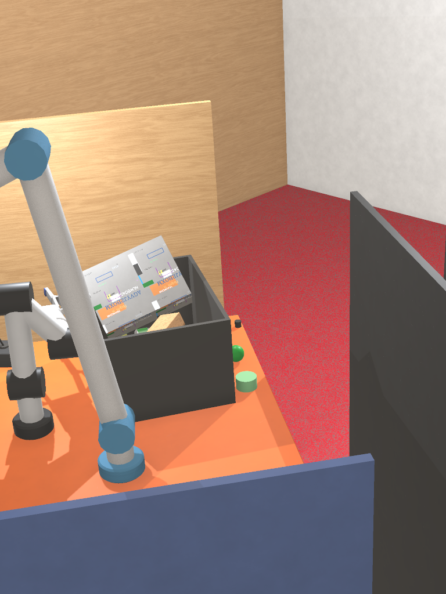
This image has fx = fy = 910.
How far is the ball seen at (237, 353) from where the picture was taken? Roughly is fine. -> 2.3 meters
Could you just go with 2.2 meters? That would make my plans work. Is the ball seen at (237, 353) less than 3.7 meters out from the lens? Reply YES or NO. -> YES
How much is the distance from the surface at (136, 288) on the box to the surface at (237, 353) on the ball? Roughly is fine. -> 0.3 meters
